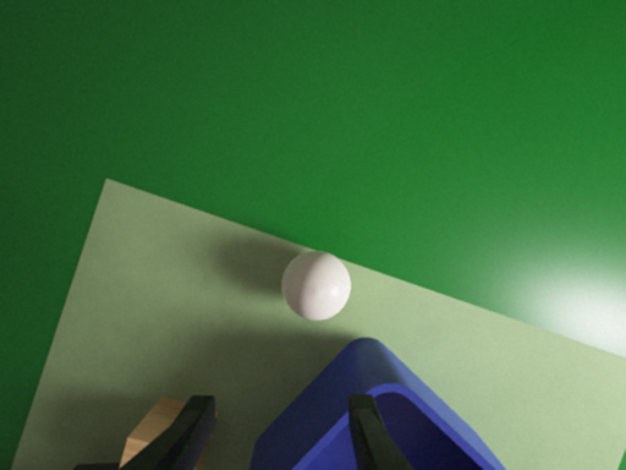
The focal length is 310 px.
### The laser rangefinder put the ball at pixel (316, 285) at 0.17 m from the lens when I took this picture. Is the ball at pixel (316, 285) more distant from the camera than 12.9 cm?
Yes

